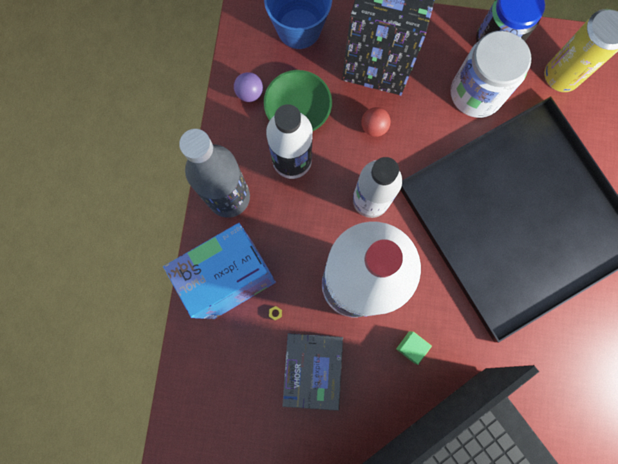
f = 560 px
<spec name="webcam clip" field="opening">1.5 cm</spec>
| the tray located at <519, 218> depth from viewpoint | 77 cm |
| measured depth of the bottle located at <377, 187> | 65 cm |
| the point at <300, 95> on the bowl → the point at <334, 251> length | 35 cm |
